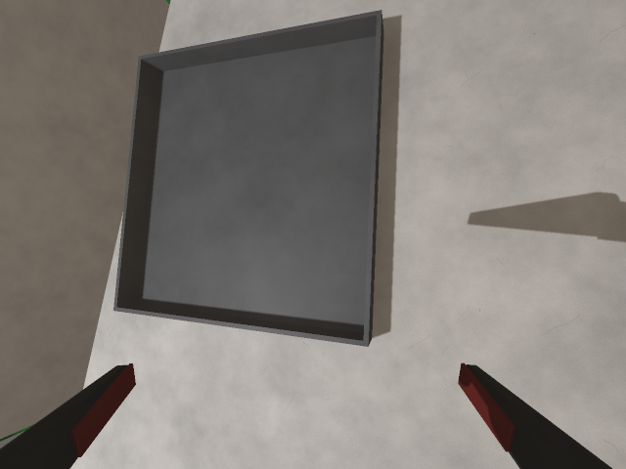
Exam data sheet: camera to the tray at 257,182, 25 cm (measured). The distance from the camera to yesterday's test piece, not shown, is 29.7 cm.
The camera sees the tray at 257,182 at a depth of 25 cm.
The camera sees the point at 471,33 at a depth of 21.2 cm.
